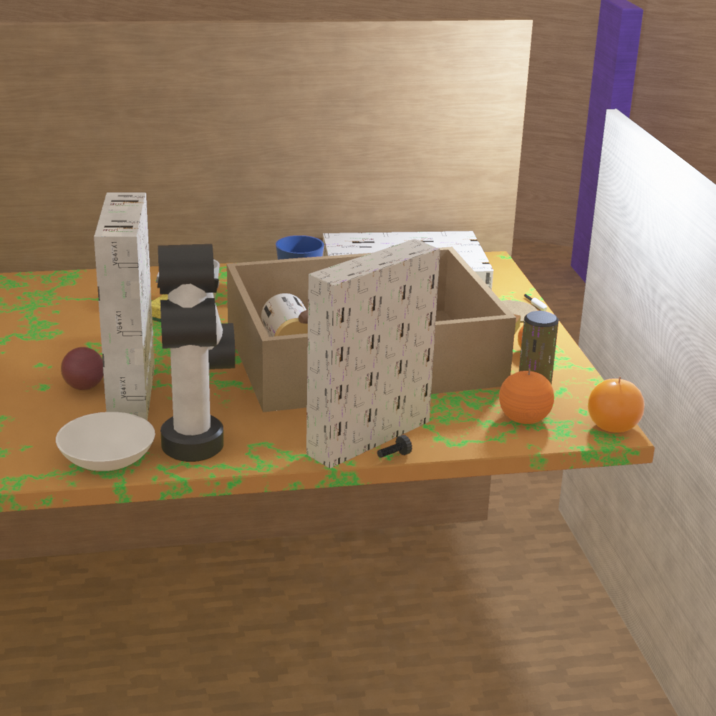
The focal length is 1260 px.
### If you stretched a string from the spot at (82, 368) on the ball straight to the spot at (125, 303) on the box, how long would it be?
0.19 m

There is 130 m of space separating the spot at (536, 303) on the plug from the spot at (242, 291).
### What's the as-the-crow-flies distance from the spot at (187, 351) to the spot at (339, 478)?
0.28 m

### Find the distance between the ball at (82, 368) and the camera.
1.91 m

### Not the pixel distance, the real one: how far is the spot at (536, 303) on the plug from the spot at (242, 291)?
Roughly 0.57 m. The 130 m figure must have the wrong number or unit.

